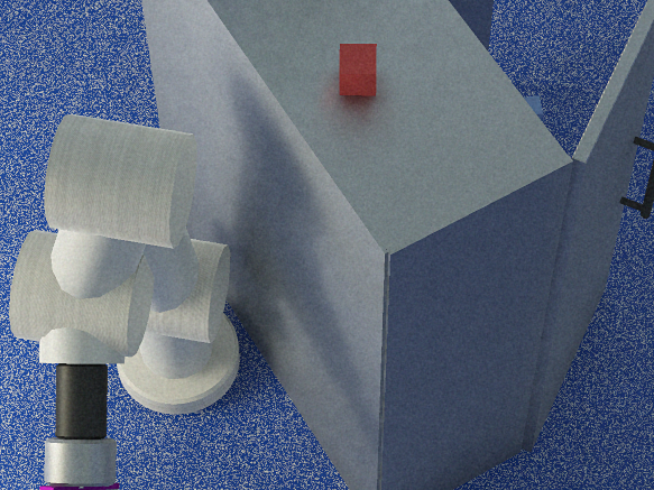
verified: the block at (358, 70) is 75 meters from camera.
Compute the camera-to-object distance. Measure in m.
75 meters can't be right. It looks like about 1.8 meters.

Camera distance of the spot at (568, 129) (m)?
2.54 meters

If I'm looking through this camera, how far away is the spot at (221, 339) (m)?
2.35 meters

